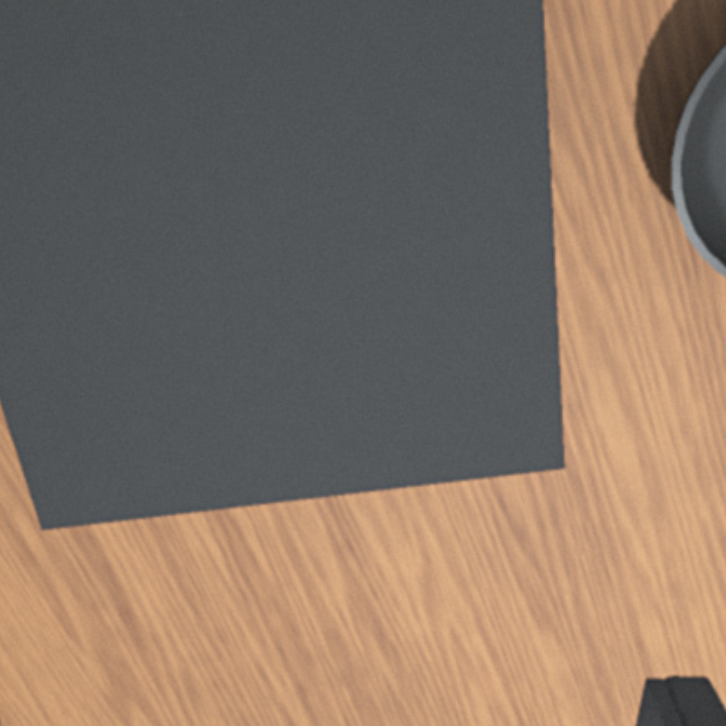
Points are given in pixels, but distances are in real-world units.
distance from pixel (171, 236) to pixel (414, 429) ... 10.5 centimeters.
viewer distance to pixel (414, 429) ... 32.1 centimeters.
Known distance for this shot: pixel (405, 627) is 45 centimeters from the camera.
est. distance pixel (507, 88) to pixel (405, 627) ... 27.4 centimeters.
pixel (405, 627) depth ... 45 centimeters.
